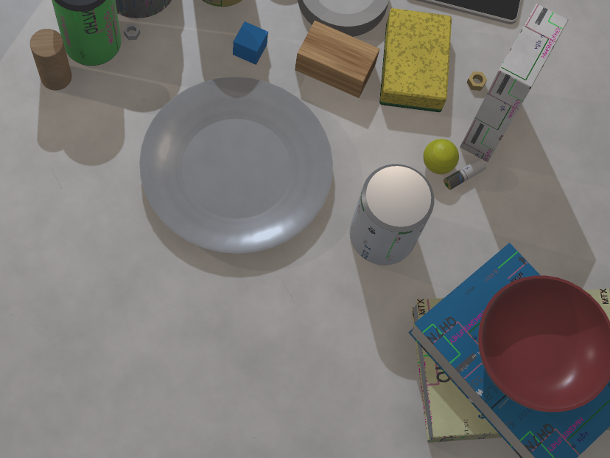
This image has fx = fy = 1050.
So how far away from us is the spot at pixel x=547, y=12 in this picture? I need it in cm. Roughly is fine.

106 centimetres.

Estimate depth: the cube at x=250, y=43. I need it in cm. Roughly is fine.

119 centimetres.

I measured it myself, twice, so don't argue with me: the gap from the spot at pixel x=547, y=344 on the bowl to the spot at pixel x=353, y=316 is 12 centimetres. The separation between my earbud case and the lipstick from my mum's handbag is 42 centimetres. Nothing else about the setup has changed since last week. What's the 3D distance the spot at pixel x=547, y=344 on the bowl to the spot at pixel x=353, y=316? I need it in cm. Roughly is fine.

12 centimetres.

